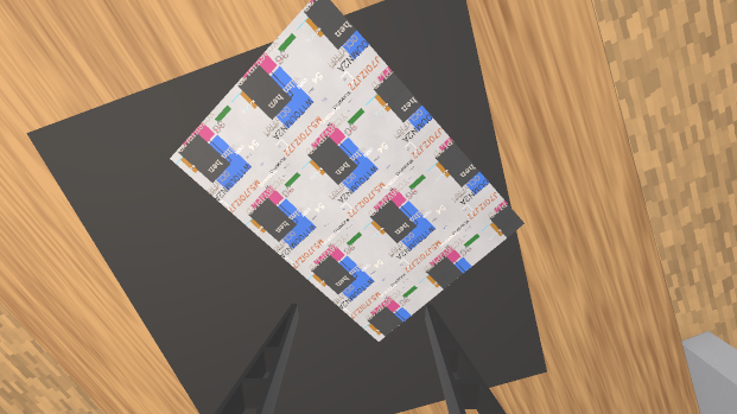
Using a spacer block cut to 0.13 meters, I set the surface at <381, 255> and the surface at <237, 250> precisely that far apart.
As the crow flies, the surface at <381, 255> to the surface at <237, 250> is 0.13 meters.
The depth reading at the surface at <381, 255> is 0.315 meters.
